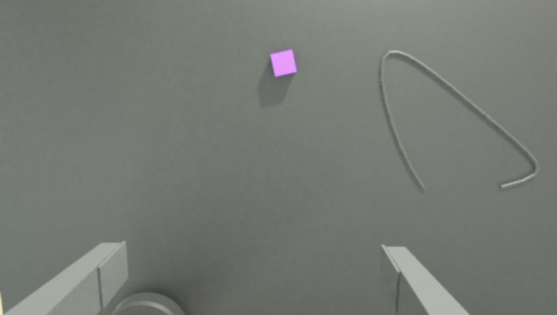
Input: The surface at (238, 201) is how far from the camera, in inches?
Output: Roughly 16.9 inches
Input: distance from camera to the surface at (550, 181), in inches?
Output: Roughly 16.6 inches
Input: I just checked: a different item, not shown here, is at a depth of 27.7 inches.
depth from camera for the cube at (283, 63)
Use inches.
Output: Roughly 14.8 inches
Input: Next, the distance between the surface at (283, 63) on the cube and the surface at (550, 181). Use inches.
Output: Roughly 12.2 inches
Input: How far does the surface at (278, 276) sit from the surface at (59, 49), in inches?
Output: Roughly 13 inches
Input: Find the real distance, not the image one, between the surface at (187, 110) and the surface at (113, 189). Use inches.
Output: Roughly 4.7 inches
